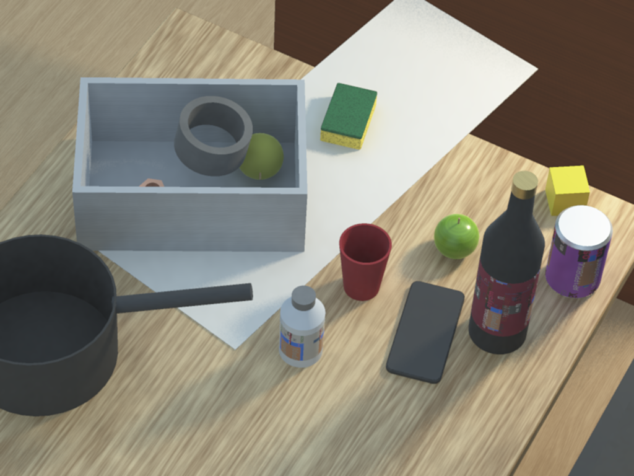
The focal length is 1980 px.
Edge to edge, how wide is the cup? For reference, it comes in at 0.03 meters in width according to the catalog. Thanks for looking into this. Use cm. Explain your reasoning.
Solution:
True size = 3.0 cm (your figure)
There's nothing to calculate: the width is 3.0 cm.
